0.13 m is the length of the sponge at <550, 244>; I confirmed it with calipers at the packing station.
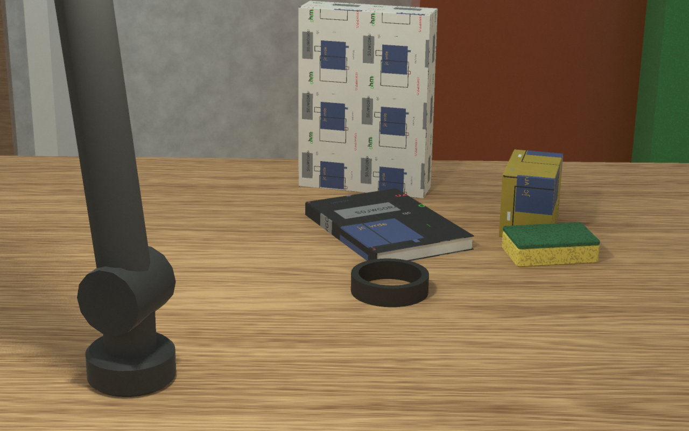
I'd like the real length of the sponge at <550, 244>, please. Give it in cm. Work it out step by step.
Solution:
Actual size ≈ 13.0 cm (as stated)
There's nothing to calculate: the length is 13.0 cm.
